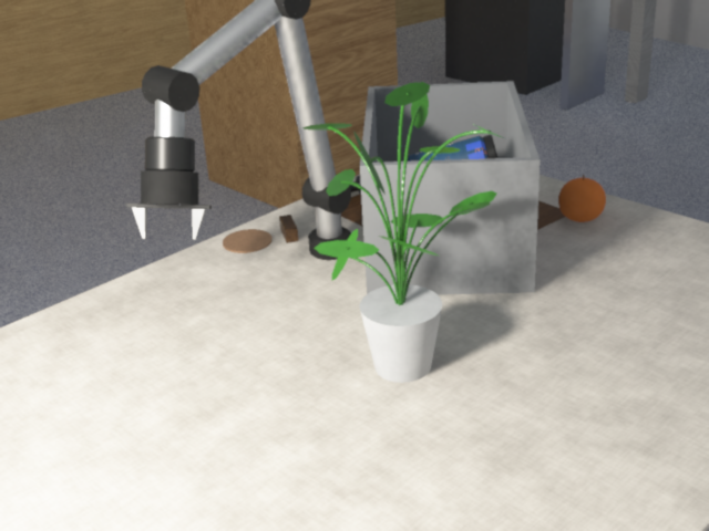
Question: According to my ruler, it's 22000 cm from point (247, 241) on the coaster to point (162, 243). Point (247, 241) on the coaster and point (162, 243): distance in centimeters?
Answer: 22000 cm can't be right. It looks like about 181 cm.

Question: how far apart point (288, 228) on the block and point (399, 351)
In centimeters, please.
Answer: about 49 cm

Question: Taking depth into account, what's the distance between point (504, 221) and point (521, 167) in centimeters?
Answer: about 9 cm

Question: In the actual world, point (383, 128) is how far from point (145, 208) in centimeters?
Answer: about 55 cm

